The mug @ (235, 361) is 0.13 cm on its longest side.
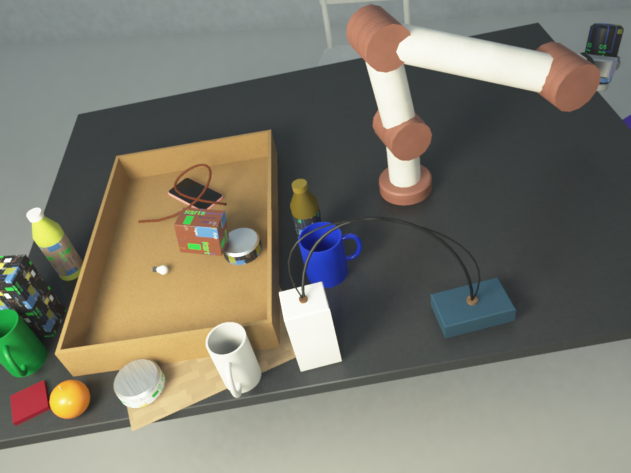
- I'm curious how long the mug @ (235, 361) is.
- Roughly 12.9 cm. The 0.13 cm figure must have the wrong number or unit.
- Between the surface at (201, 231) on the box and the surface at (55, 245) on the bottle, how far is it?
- 32.4 cm
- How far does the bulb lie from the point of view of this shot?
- 126.1 cm
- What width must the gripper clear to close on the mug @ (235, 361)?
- 6.6 cm
